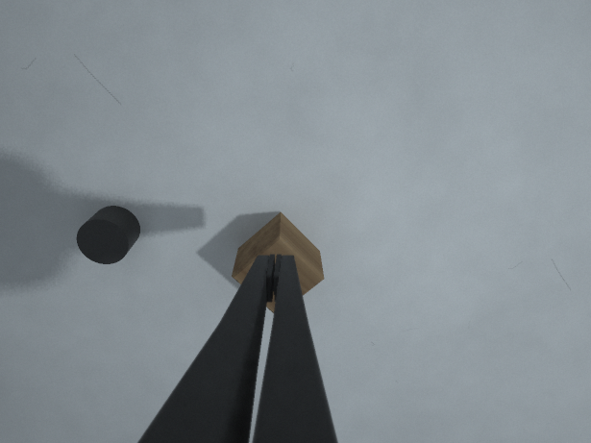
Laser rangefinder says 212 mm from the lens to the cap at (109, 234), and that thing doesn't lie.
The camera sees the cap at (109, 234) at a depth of 212 mm.
